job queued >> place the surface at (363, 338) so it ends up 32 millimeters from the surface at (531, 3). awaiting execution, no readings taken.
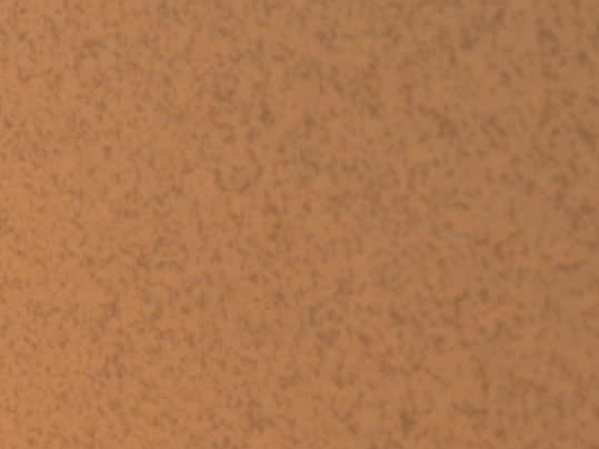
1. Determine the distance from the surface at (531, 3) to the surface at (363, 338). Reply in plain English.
The 3D distance between the surface at (531, 3) and the surface at (363, 338) comes to 48 millimeters.
